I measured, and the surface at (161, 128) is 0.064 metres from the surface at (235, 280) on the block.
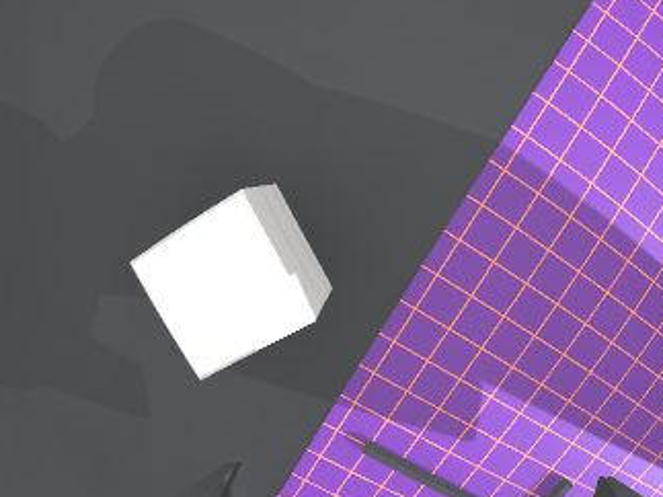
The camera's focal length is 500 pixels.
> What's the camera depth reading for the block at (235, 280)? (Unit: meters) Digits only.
0.116
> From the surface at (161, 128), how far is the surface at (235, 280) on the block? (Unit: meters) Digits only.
0.064
